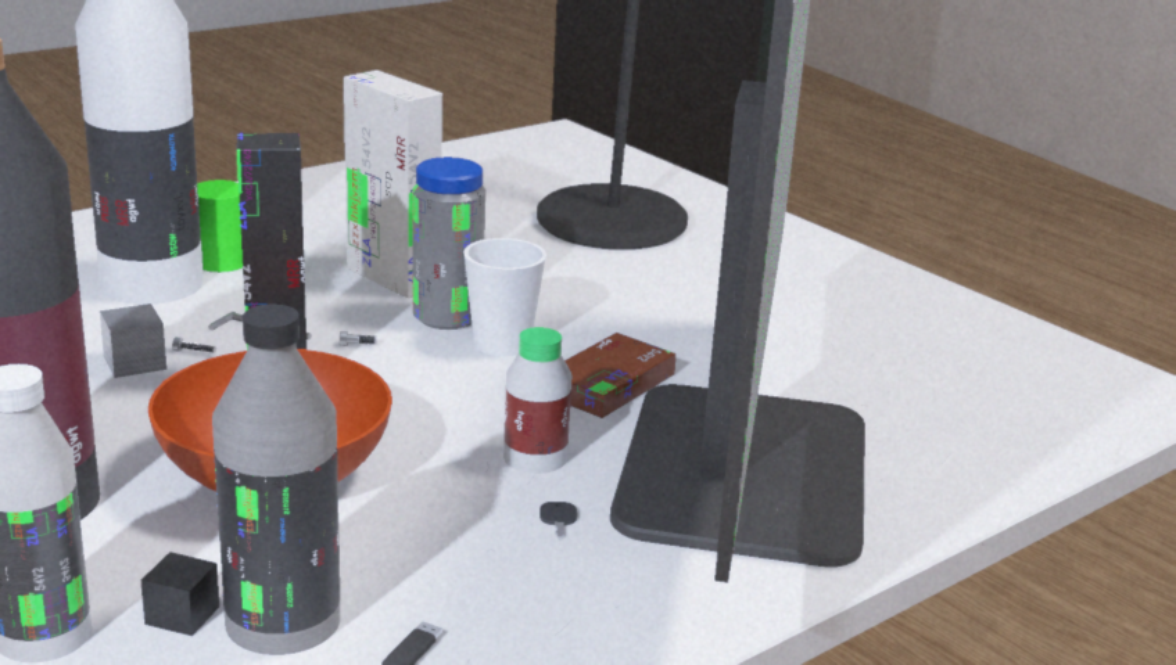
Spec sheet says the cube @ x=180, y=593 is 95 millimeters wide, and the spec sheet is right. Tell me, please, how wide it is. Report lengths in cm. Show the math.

Real span = 9.5 cm (from the question)
So the width is 9.5 cm.
